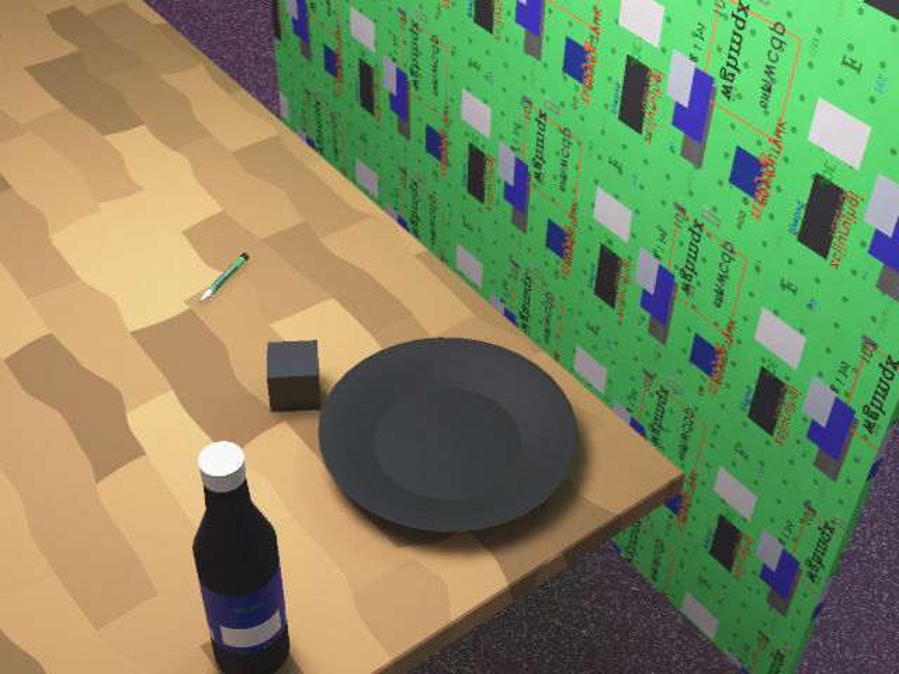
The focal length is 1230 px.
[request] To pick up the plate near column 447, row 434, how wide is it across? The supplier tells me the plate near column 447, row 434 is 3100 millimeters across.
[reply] About 235 millimeters, going by the photo. Is 3100 millimeters a typo?
